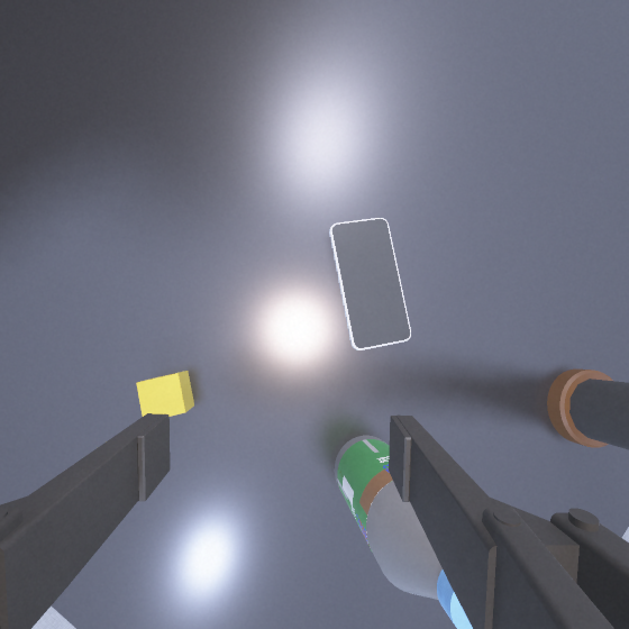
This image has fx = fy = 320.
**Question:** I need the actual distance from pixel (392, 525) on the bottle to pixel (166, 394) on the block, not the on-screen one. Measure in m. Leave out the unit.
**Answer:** 0.213

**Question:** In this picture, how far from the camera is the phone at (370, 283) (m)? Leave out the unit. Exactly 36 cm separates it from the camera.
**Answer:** 0.36

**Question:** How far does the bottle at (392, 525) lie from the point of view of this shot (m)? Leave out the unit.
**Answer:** 0.207

